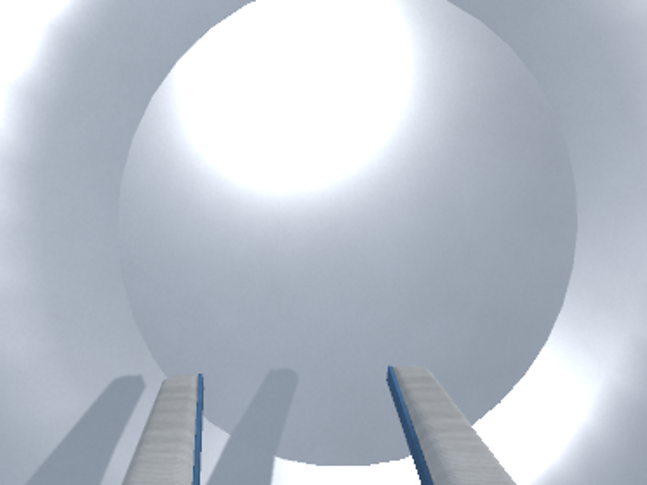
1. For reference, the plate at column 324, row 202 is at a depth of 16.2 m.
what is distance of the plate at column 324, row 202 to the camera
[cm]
That 16.2 m doesn't fit this picture. I'd estimate 16.2 centimetres.
